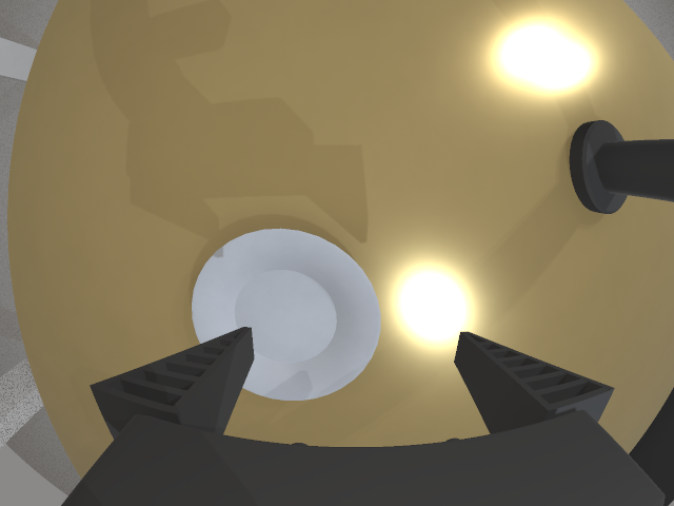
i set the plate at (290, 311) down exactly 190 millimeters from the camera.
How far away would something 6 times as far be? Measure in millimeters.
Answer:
1140 millimeters
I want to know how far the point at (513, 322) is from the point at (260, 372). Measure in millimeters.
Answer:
202 millimeters
